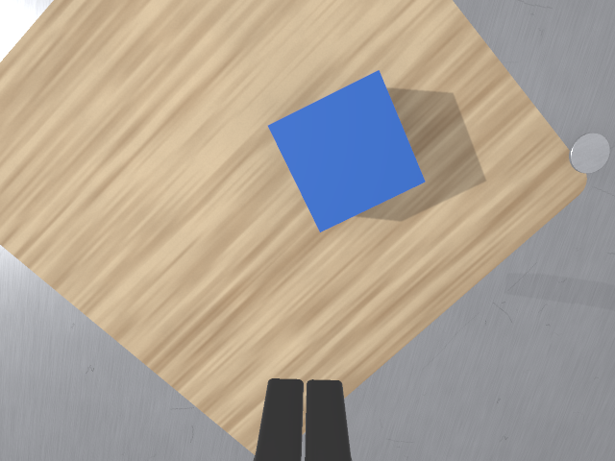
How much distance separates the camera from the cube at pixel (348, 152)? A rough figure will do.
Approximately 17 cm.
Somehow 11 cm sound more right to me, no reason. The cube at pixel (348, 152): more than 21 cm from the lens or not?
nope
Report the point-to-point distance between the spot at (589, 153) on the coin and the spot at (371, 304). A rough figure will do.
I'd say 15 cm.
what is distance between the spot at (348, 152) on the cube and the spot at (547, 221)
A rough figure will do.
Estimated: 14 cm.
